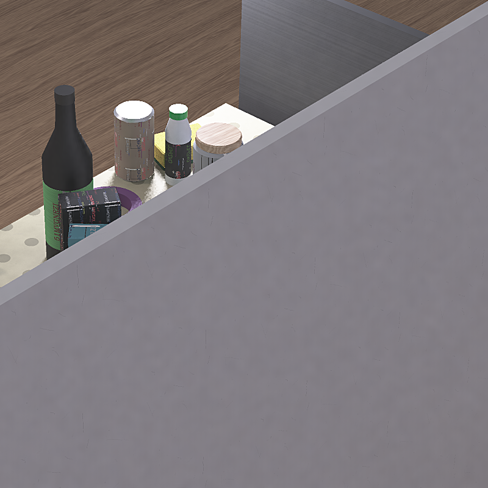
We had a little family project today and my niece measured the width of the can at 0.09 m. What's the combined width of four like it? 0.36 m.
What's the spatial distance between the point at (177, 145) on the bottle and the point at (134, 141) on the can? 0.1 m.
